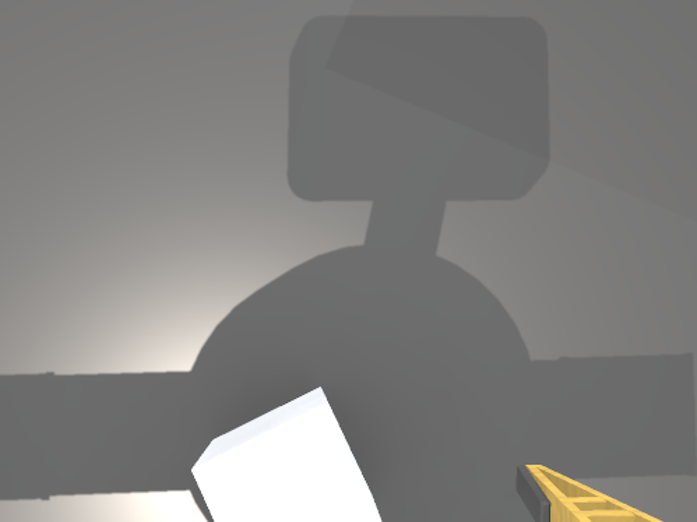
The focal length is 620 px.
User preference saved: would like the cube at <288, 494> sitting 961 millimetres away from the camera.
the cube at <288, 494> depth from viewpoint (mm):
118
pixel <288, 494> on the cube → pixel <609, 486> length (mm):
81
